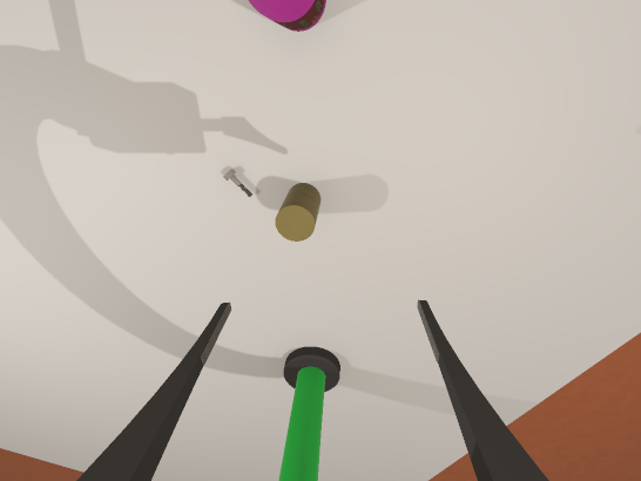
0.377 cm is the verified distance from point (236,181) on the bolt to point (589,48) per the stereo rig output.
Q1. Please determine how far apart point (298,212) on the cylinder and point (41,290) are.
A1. Around 0.431 m.

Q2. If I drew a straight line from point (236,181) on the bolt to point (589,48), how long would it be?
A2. 0.377 cm can't be right. It looks like about 0.377 m.

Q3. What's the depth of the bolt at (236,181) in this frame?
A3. I'd say 0.376 m.

